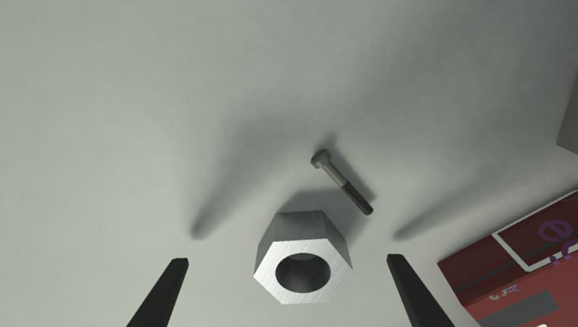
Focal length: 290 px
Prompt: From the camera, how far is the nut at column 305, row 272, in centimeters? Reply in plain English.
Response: About 11.9 cm.

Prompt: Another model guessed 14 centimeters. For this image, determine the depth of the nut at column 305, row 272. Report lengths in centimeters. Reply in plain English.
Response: Depth: 11.9 cm.

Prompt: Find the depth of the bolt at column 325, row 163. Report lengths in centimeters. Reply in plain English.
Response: 9.6 cm.

